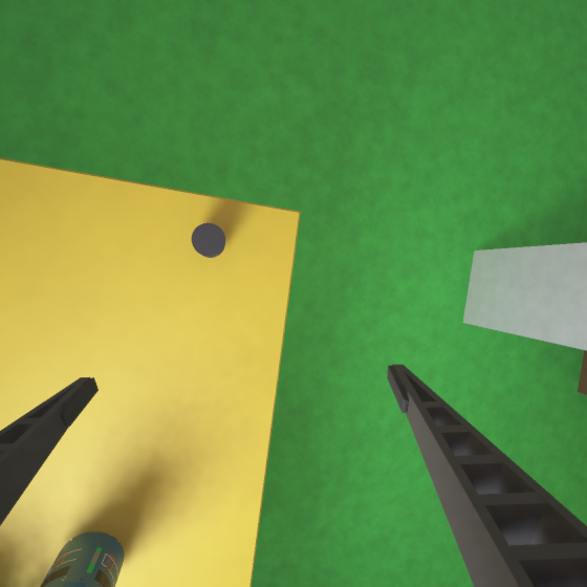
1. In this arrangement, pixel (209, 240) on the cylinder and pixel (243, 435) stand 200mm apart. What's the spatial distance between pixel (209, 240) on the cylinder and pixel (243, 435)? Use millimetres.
200mm
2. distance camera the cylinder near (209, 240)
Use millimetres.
281mm
